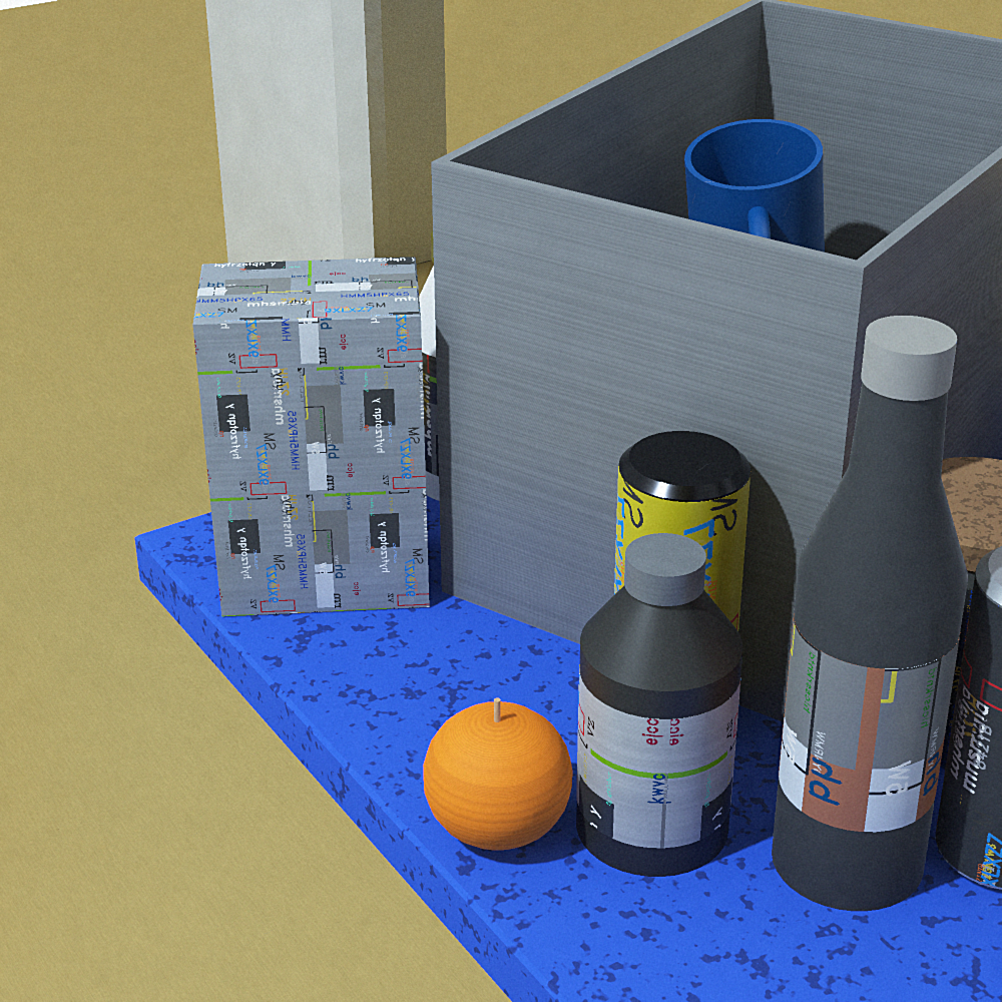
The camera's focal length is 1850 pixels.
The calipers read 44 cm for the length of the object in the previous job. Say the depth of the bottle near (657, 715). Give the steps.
Actual size ≈ 13.9 cm
Edge pixels: (653, 876), (665, 533)
Size in pixels = √((665 - 653)² + (876 - 533)²) = 343 px
Distance = focal length · actual size / size in pixels = 1850 · 13.9 / 343 = 75.0 cm
